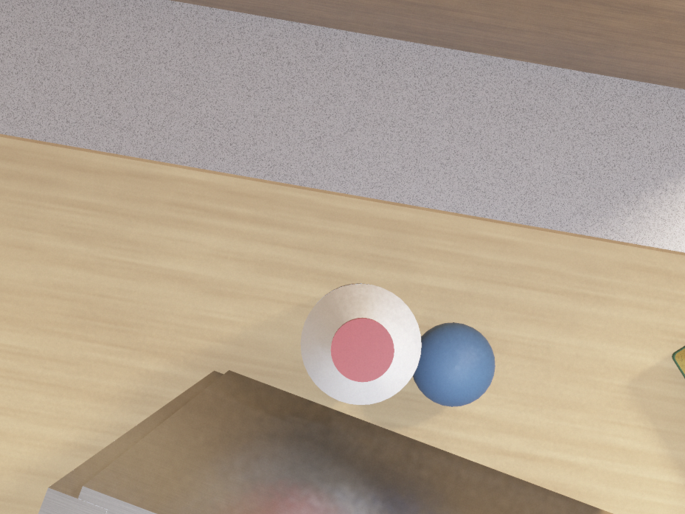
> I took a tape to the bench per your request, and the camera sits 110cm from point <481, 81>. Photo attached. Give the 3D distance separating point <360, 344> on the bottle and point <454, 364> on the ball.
roughly 9.4cm
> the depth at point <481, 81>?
110cm
